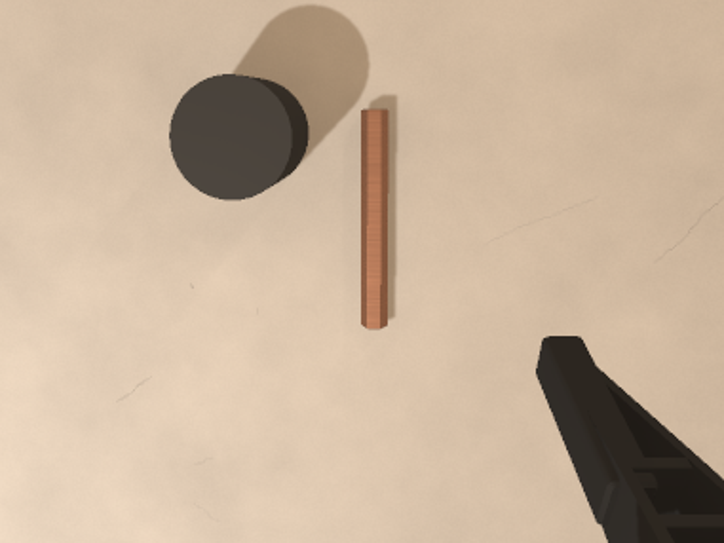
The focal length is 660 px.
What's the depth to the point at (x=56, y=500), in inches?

10.8 in or so.

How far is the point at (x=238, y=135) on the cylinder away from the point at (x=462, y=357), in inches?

Around 4.5 in.

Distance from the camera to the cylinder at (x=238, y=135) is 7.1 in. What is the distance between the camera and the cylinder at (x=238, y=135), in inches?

7.1 in.

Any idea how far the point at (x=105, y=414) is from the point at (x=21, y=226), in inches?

It comes to 2.9 in.

